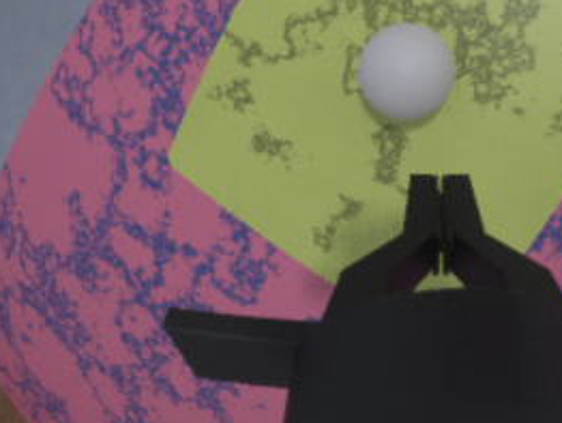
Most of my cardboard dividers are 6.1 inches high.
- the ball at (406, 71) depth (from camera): 9.2 inches.
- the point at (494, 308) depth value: 2.7 inches.
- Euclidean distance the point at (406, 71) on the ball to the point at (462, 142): 3 inches.
